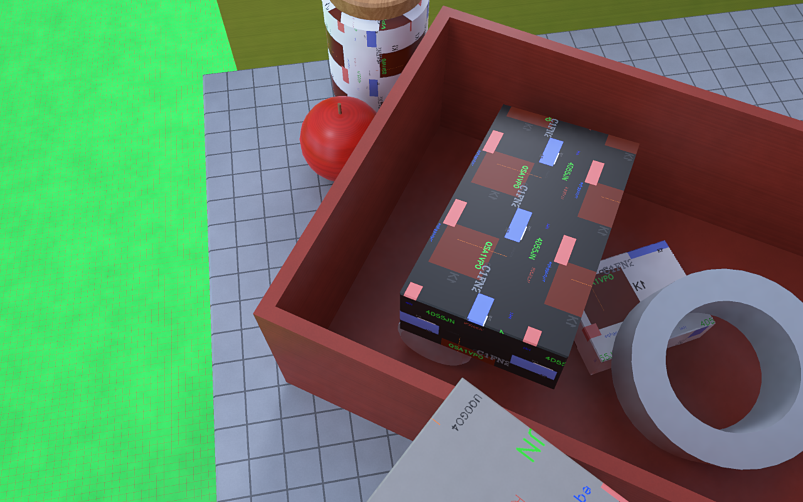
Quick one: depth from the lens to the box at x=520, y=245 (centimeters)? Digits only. 37.9
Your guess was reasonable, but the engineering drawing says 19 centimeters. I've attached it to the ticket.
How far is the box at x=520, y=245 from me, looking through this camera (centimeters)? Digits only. 19
